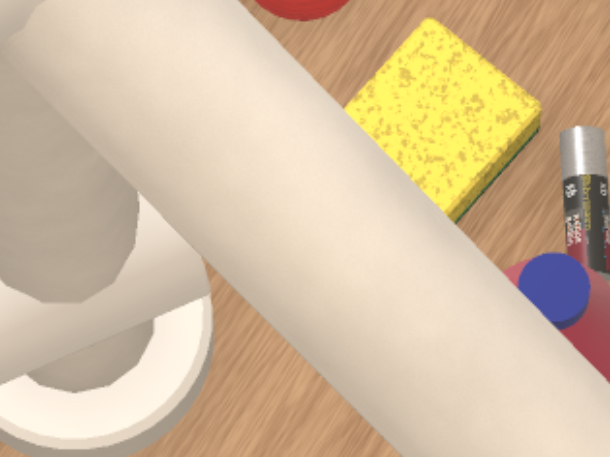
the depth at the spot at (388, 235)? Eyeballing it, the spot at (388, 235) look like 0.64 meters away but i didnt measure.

1.63 meters

